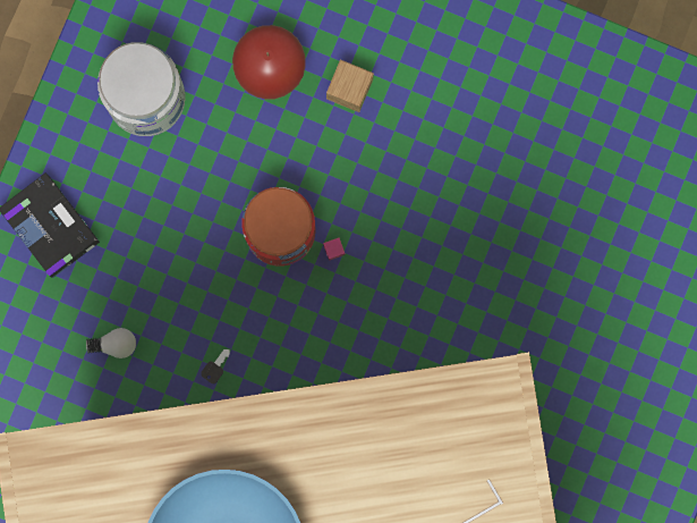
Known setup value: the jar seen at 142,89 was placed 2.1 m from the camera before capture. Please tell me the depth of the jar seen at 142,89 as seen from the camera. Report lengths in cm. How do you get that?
Distance from the camera = 210.0 cm (from the question)
So the depth is 210.0 cm.
